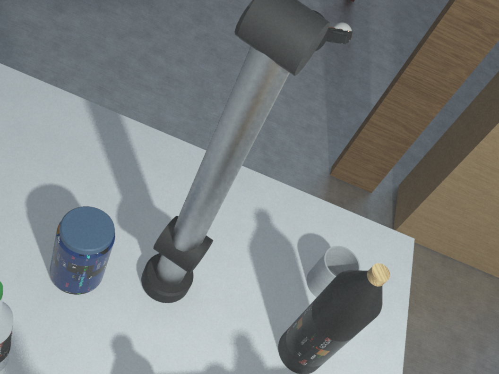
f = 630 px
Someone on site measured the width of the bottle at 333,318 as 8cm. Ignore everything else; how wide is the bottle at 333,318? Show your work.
Real span: about 8.0 cm (your figure)
There's nothing to calculate: the width is 8.0 cm.
